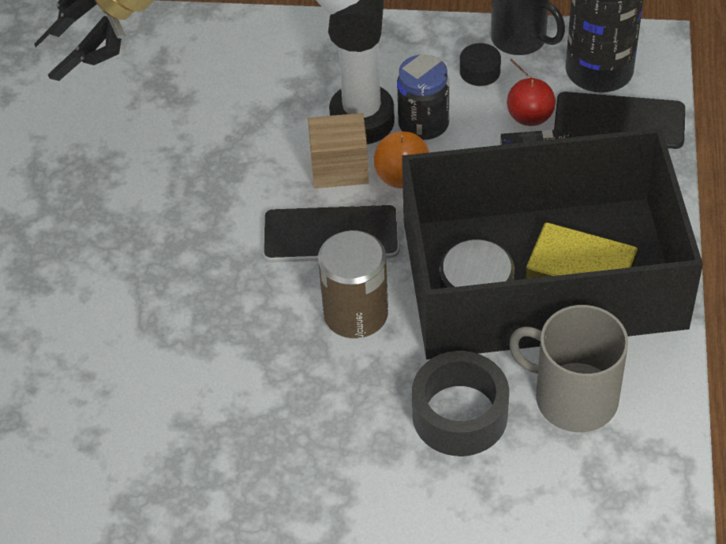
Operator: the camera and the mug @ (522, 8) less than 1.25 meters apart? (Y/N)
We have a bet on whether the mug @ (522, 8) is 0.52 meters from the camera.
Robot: N
